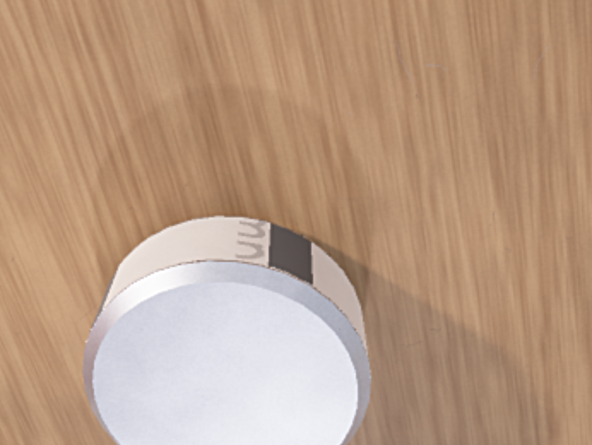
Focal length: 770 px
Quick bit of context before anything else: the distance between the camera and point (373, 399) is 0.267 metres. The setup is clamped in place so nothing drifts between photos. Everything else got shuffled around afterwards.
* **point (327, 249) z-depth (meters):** 0.239
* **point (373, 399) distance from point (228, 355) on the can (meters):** 0.073
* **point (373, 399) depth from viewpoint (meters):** 0.267
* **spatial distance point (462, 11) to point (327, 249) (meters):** 0.08
